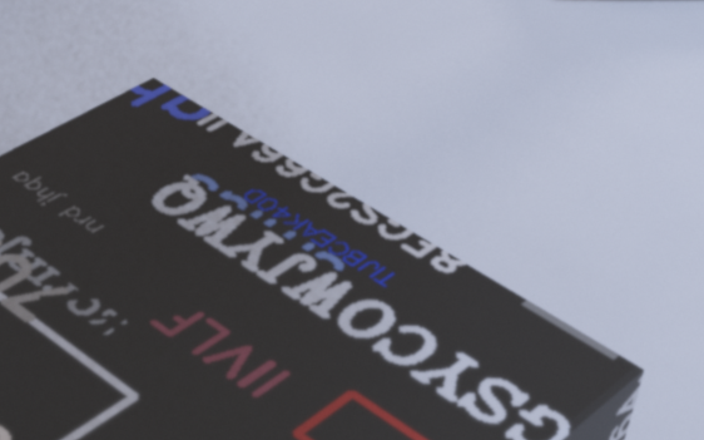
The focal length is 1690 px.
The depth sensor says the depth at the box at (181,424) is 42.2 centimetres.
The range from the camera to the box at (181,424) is 42.2 centimetres.
